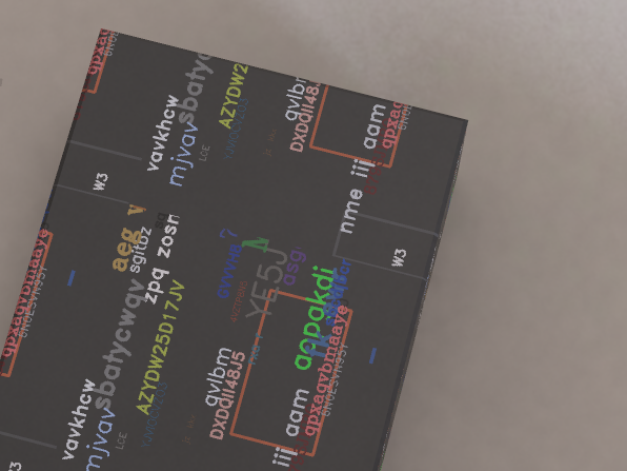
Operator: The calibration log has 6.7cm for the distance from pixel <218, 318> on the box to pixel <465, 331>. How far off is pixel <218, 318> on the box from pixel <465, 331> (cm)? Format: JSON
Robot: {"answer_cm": 6.7}
